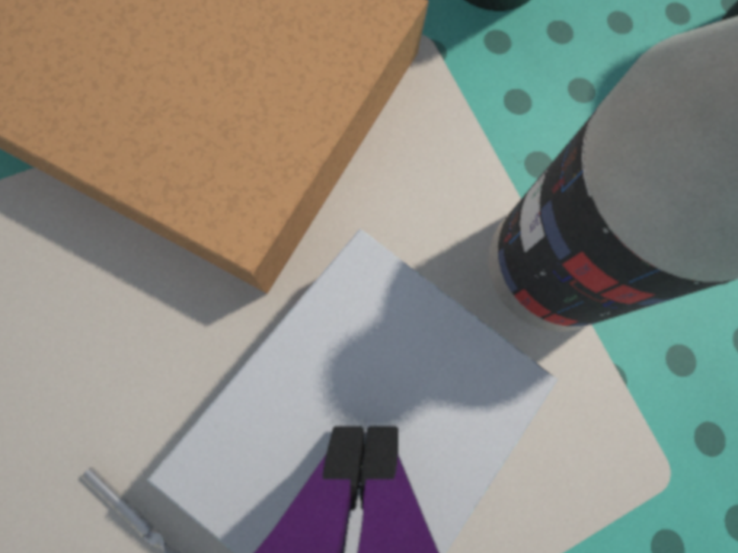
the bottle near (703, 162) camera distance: 0.1 m
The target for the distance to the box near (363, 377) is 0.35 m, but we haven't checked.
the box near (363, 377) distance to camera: 0.17 m
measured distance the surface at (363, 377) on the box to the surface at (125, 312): 0.1 m
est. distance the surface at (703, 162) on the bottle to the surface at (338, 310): 0.11 m
